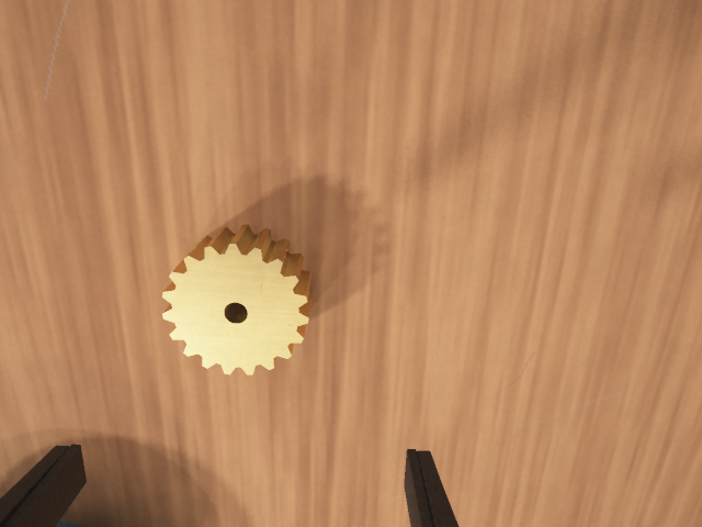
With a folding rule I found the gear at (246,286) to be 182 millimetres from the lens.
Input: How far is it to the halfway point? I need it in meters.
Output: 0.091 m.
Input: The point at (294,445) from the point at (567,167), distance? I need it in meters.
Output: Around 0.184 m.
